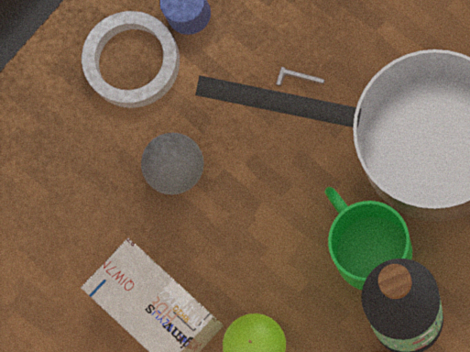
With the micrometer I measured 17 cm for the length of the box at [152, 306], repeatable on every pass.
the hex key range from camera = 253 cm
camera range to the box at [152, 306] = 237 cm
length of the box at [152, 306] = 17 cm
